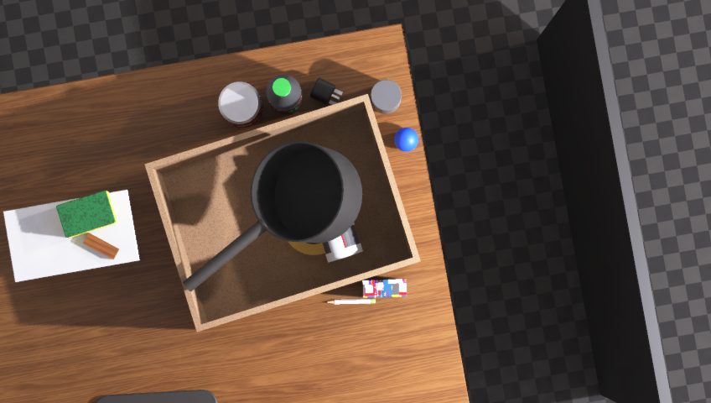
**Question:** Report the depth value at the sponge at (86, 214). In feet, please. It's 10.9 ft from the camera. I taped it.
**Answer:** 10.9 ft.

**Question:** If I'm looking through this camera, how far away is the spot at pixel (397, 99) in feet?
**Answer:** ~11.3 ft.

